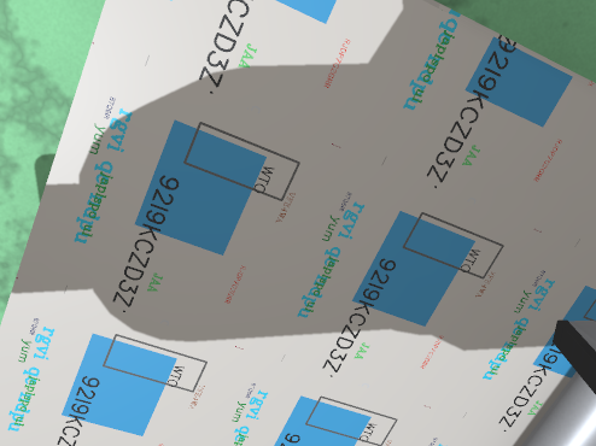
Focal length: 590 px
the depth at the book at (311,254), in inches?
5 inches
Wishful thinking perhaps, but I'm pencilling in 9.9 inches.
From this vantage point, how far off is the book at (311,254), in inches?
5 inches
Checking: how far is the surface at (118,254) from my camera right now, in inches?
4.7 inches
